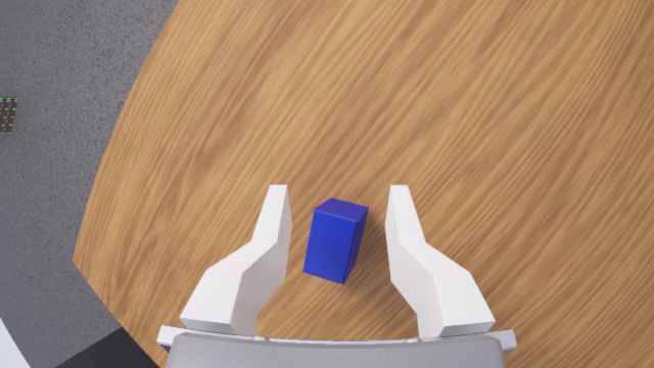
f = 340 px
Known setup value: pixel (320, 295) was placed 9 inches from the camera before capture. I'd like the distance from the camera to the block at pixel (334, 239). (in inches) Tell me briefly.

The distance between the lens and the block at pixel (334, 239) is 7.1 inches.

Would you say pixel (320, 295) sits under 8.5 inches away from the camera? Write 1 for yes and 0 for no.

0

